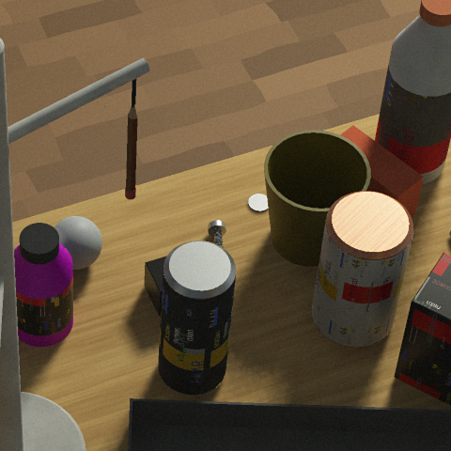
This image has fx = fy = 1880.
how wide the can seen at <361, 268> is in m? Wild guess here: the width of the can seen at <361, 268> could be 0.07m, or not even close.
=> 0.06
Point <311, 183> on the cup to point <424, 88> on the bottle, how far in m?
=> 0.12
